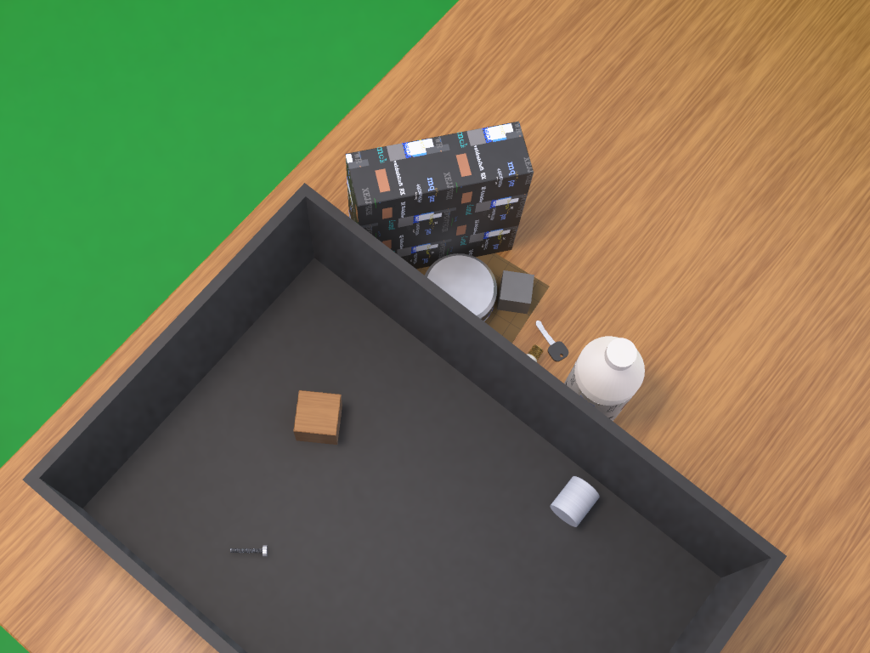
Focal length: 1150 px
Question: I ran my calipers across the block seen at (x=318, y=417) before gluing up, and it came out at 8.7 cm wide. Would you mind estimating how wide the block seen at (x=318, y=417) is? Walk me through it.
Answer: Physical size = 8.7 cm (as stated)
So the width is 8.7 cm.
